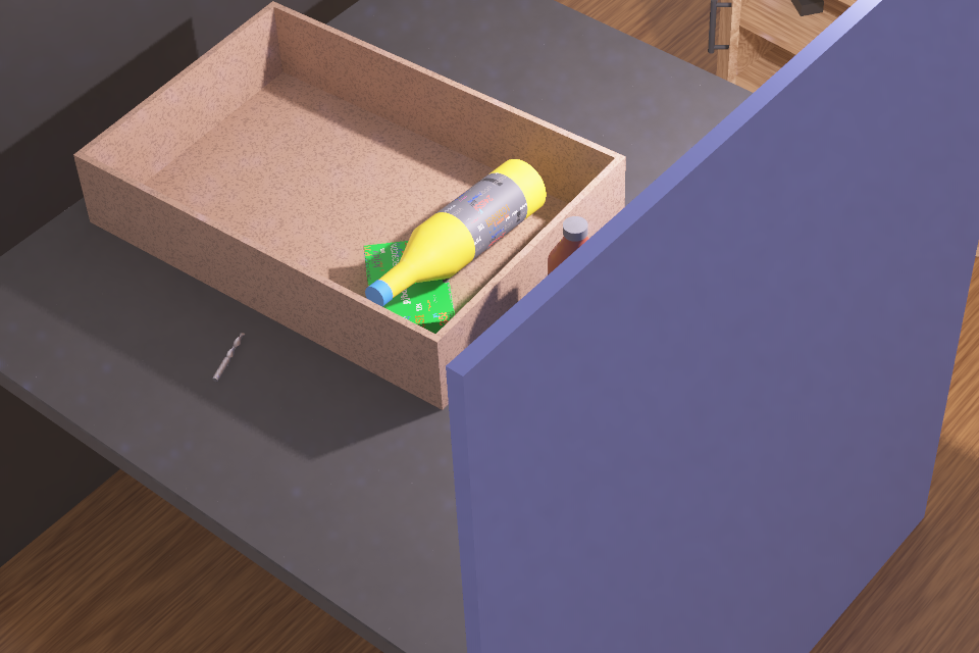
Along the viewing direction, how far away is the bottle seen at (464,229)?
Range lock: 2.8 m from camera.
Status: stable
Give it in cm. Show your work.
Distance = 280.0 cm (as stated)
No estimate is needed, so the answer is 280.0 cm.
